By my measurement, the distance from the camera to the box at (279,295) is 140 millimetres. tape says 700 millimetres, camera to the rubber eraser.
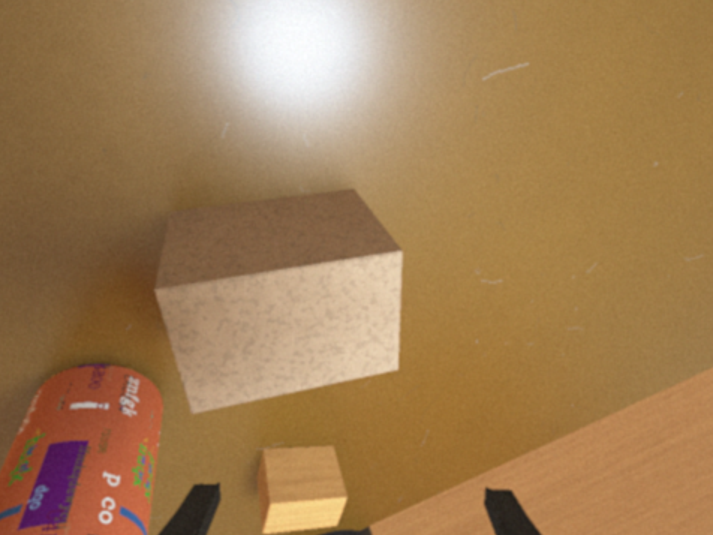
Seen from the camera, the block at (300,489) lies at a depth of 242 millimetres.
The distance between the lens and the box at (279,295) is 140 millimetres.
